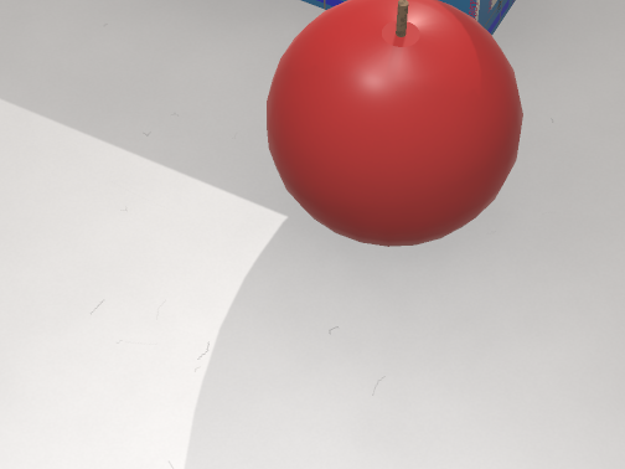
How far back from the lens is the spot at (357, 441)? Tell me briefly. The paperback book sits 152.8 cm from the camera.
47.4 cm or so.
